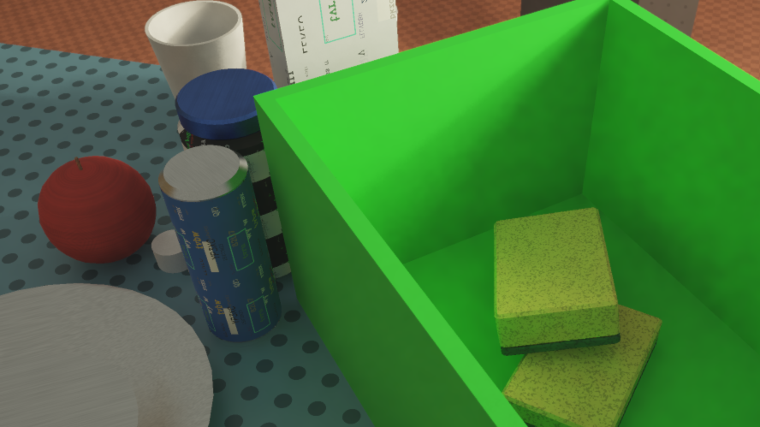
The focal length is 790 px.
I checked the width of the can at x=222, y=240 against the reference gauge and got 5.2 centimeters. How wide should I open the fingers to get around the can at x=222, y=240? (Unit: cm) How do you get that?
Actual span ≈ 5.2 cm (as stated)
There's nothing to calculate: the width is 5.2 cm.
